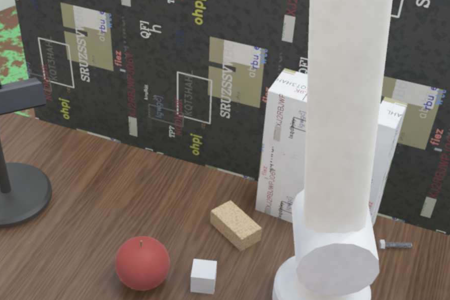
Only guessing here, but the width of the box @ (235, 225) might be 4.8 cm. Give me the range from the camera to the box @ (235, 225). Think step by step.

True span ≈ 4.5 cm
Edges: (225, 236), (246, 214)
Span in pixels = √((246 − 225)² + (236 − 214)²) = 30 px
Focal length ≈ 710 px
Depth = focal length × true span ÷ span in pixels = 710 × 4.5 ÷ 30 = 106.5 cm
